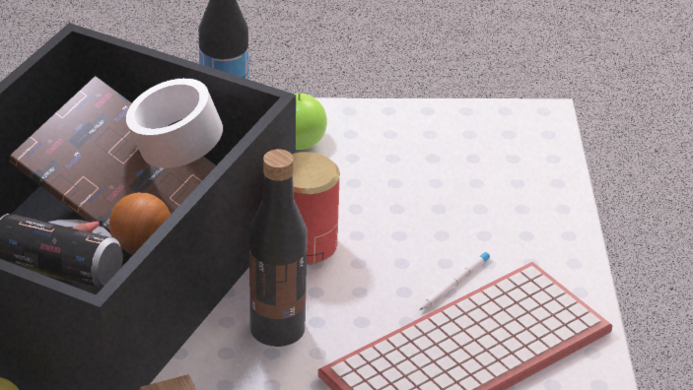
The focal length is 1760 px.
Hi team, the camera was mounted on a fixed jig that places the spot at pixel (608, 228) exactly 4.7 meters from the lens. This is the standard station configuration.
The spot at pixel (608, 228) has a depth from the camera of 4.7 meters.
